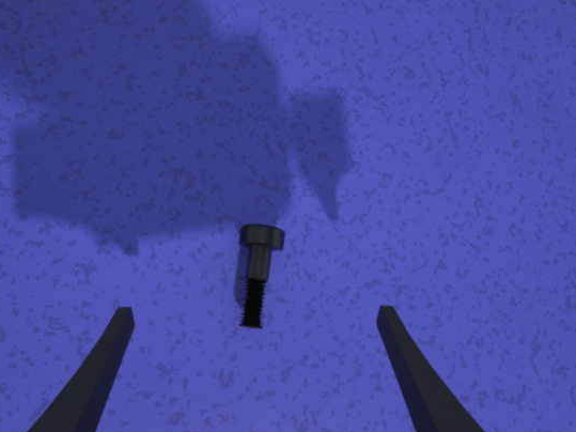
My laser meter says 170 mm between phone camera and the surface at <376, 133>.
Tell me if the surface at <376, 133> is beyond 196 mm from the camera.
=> no
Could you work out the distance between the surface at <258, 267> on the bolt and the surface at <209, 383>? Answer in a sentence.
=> The vector from the surface at <258, 267> on the bolt to the surface at <209, 383> has a length of 46 mm.
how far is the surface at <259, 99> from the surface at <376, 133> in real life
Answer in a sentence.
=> Taking depth into account, the surface at <376, 133> and the surface at <259, 99> are 55 mm apart.
